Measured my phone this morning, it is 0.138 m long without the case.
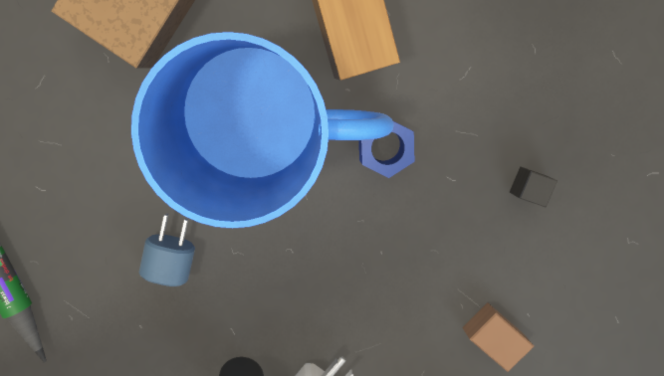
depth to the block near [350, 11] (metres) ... 0.291
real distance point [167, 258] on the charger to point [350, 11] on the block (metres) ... 0.181
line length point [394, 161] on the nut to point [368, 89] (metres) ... 0.049
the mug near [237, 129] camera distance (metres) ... 0.347
